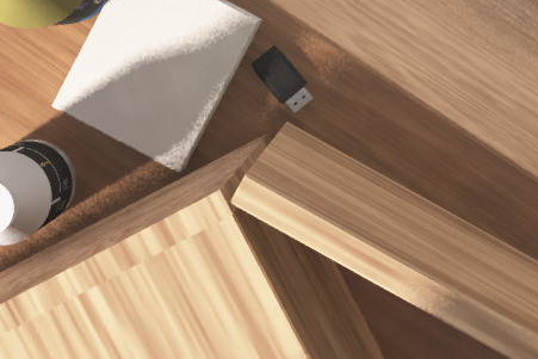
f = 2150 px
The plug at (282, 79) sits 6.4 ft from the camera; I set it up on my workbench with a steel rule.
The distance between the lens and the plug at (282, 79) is 6.4 ft.
